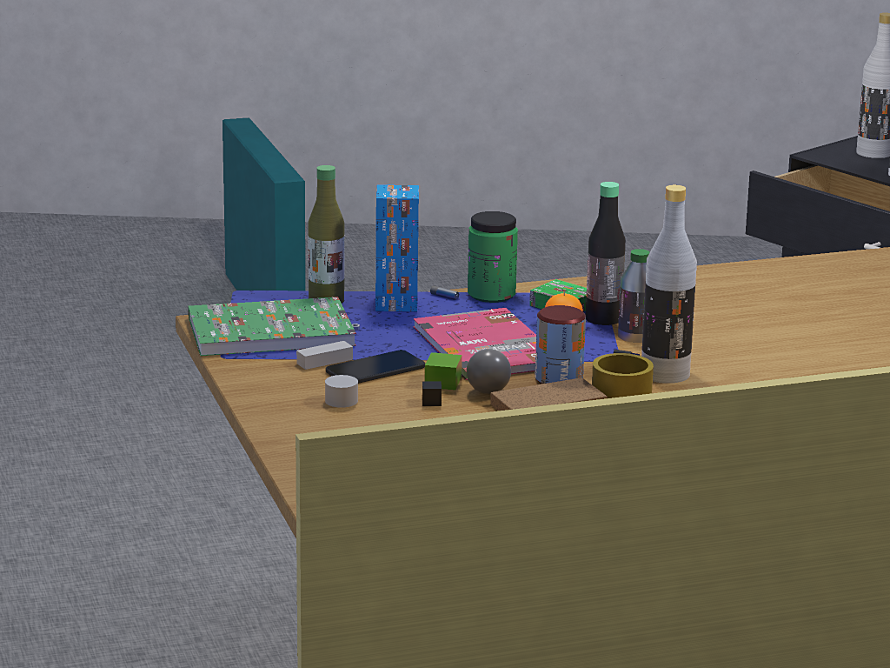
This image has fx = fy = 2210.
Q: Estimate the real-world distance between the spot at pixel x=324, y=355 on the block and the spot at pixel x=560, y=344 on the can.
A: 0.37 meters
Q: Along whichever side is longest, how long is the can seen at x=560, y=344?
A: 0.11 meters
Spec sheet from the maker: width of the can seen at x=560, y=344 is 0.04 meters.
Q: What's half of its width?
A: 0.02 meters
